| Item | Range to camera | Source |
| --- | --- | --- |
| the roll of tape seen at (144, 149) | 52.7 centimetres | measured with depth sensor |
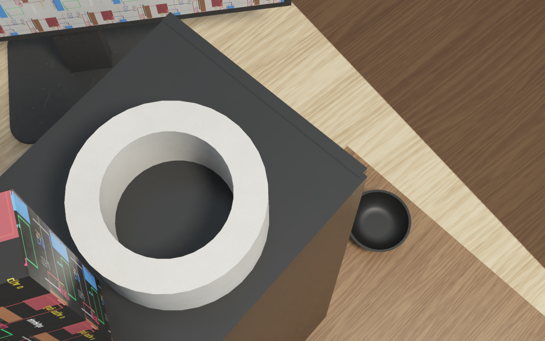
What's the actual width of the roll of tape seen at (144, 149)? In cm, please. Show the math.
Distance ≈ 52.7 cm (from the question)
Edge pixels: (97, 272), (246, 134)
Size in the image = √((246 - 97)² + (272 - 134)²) = 203 px
Focal length ≈ 830 px
Real size = distance · size in the image / focal length = 52.7 · 203 / 830 = 12.9 cm
